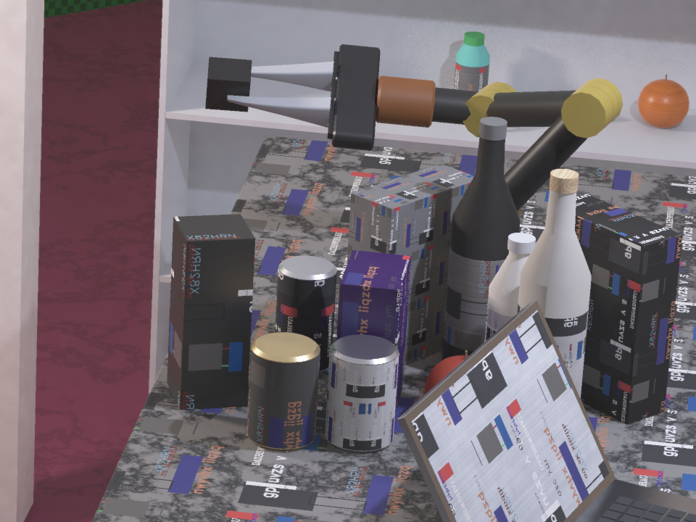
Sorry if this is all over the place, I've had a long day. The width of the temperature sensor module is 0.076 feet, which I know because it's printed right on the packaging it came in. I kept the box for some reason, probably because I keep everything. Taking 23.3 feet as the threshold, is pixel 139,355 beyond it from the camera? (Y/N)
N
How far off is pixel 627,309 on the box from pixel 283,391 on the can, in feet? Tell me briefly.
Straight line: 1.3 feet.
